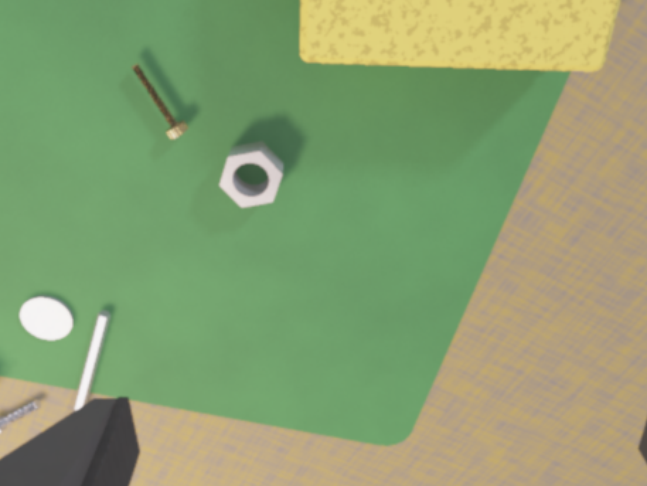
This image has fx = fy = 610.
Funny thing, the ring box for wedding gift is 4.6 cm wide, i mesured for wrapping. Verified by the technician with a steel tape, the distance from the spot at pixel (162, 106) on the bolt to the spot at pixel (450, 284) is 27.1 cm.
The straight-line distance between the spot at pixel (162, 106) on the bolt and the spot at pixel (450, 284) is 27.1 cm.
